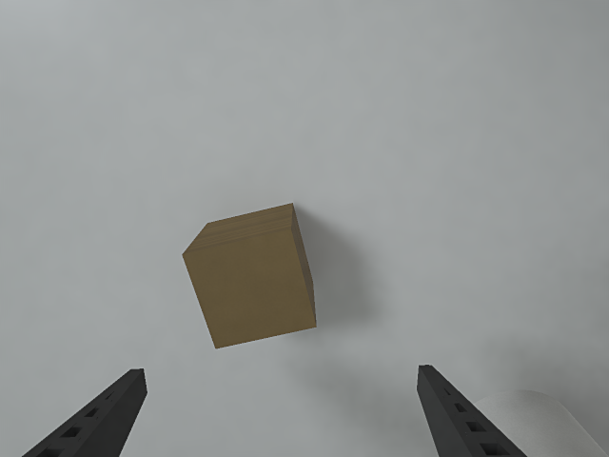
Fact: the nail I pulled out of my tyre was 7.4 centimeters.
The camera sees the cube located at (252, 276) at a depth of 14 centimeters.
